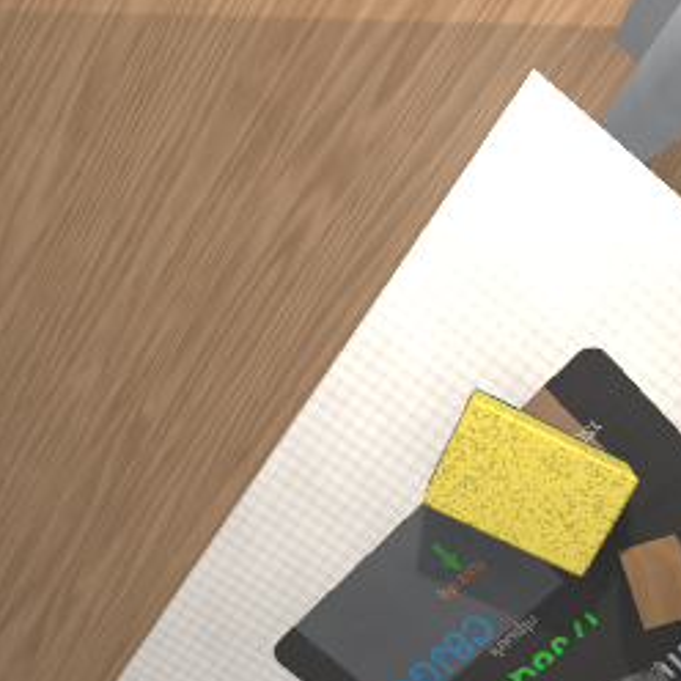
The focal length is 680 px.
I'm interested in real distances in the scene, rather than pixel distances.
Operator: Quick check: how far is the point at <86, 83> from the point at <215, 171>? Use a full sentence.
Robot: The Euclidean distance from the point at <86, 83> to the point at <215, 171> measures 203 mm.
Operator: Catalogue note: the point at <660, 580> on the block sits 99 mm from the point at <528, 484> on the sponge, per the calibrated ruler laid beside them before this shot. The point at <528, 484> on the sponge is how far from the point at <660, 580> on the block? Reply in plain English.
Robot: Straight-line distance, the point at <660, 580> on the block to the point at <528, 484> on the sponge: 99 mm.
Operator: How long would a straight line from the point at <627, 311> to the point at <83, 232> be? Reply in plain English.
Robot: Straight-line distance, the point at <627, 311> to the point at <83, 232>: 975 mm.
